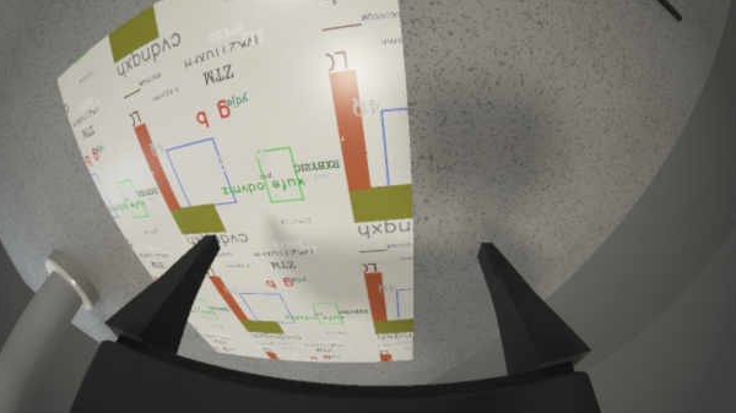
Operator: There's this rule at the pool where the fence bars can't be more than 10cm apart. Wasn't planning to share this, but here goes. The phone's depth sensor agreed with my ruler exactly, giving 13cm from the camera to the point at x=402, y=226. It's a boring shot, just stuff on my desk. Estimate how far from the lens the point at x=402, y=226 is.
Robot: 13cm
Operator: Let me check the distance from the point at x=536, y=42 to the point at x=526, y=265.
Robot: 12cm
